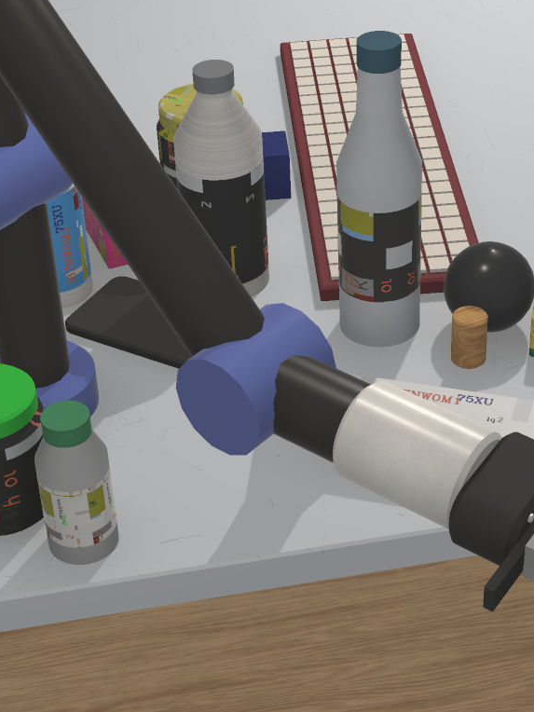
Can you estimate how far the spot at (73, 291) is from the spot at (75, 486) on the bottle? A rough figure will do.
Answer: about 30 cm
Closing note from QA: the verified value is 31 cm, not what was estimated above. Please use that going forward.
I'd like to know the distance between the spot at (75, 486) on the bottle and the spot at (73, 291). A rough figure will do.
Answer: 31 cm
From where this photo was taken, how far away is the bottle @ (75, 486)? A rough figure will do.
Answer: about 102 cm
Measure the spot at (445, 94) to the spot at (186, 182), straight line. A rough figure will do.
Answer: about 42 cm
